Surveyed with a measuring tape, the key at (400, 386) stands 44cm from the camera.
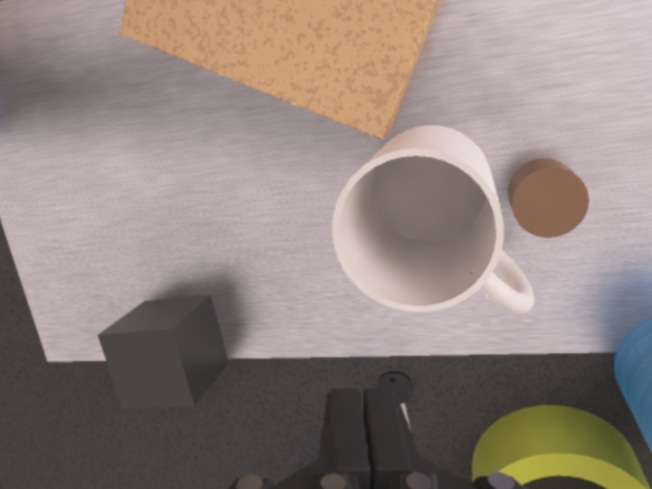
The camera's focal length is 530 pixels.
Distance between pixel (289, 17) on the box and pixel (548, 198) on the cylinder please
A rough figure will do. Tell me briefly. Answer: I get 20cm.
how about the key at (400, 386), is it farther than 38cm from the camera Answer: Yes.
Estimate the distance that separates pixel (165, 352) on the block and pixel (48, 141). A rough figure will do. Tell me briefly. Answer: 21cm
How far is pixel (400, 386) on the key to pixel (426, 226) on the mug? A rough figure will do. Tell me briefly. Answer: It comes to 14cm.
